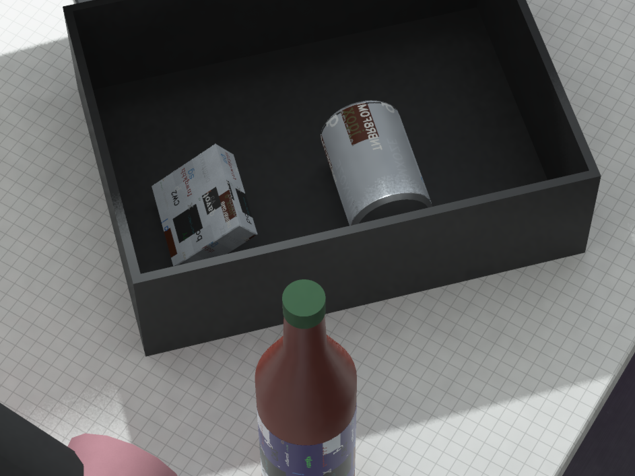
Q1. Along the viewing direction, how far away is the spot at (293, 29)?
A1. ~1.79 m

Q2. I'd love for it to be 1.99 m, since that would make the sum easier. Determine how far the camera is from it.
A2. ~1.79 m

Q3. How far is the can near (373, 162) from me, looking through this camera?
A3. ~1.64 m

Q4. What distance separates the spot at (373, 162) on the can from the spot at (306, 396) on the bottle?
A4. ~0.33 m

